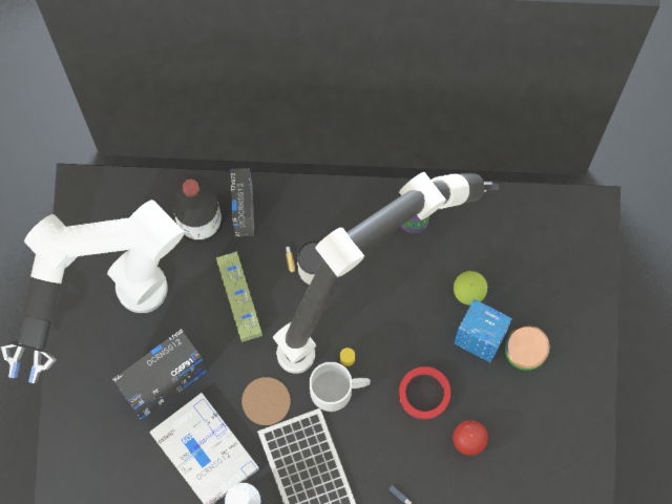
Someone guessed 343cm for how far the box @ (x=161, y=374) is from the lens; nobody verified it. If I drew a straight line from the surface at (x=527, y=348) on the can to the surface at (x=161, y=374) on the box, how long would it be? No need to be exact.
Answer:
~73cm
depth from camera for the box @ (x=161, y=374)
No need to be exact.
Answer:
~456cm
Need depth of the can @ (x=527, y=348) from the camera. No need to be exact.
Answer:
~475cm
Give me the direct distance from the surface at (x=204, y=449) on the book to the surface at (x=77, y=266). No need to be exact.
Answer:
~45cm
